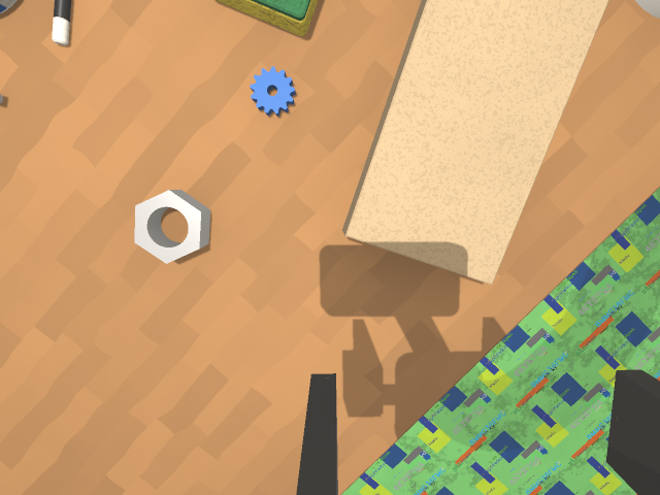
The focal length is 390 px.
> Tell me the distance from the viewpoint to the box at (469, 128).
~0.217 m
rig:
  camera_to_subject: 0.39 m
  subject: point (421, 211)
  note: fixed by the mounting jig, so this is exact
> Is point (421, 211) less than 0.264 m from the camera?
nope
